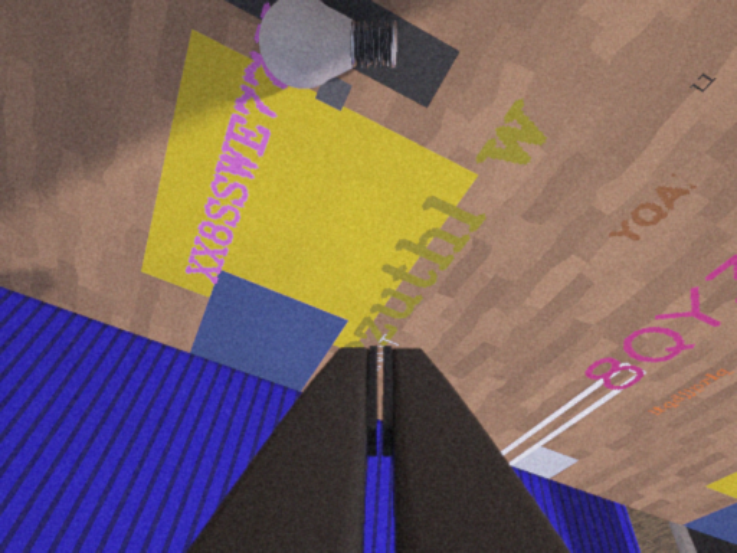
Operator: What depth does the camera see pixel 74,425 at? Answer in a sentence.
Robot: That's 51.1 cm.
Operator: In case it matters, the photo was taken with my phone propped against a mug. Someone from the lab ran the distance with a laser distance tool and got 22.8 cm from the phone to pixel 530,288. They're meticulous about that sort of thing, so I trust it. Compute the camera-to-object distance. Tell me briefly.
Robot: Depth: 22.8 cm.
